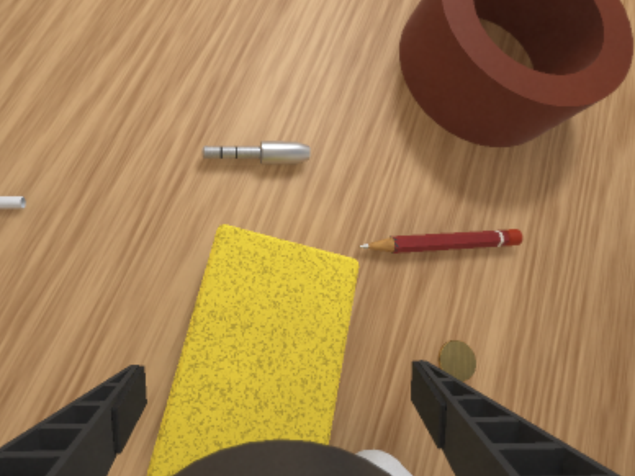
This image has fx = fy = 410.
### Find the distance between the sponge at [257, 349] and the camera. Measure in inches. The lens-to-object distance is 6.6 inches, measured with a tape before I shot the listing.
6.6 inches

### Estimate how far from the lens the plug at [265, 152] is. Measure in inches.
7.9 inches

